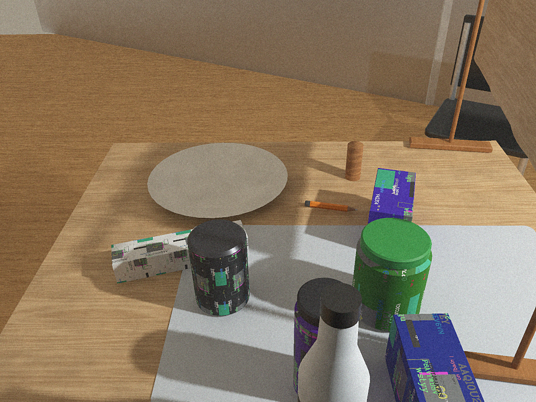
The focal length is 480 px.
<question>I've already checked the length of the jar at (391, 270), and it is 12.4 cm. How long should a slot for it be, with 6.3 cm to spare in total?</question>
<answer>That comes to 18.7 cm.</answer>
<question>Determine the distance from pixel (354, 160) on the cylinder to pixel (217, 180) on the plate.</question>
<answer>Straight line: 22.4 cm.</answer>
